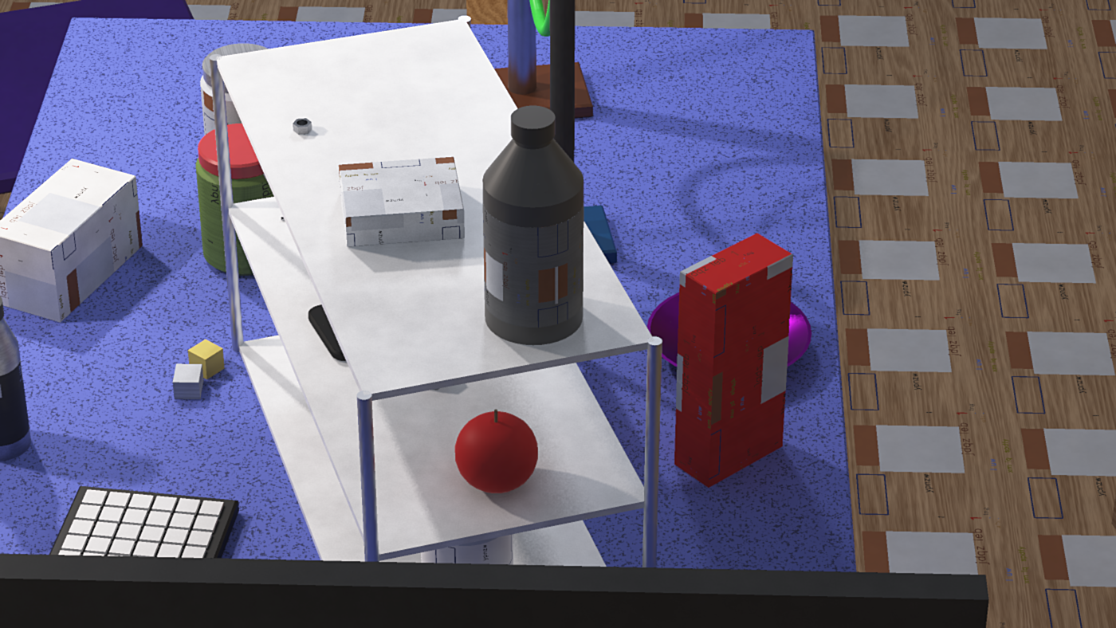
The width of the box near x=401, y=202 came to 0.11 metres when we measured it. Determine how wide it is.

0.11 metres

